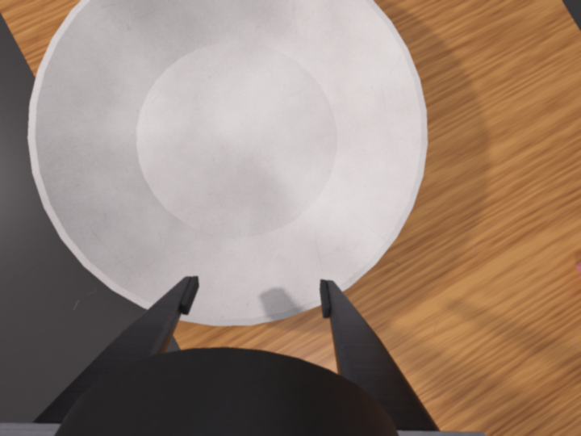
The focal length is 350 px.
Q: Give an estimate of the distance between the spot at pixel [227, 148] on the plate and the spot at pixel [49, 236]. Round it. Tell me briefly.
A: Close to 10 centimetres.
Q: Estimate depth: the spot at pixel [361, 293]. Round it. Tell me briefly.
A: About 18 centimetres.
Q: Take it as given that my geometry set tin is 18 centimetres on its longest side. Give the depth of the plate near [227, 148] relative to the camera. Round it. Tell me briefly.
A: Looks like 18 centimetres.
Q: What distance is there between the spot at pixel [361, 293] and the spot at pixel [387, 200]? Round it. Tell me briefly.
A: It's about 5 centimetres.
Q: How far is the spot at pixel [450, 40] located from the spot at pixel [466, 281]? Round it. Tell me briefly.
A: 14 centimetres or so.
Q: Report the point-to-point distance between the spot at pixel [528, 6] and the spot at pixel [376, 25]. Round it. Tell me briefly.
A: 11 centimetres or so.
